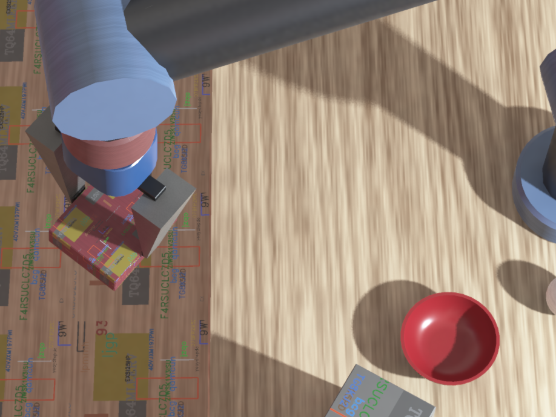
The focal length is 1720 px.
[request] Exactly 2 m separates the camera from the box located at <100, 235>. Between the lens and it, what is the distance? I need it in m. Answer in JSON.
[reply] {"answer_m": 2}
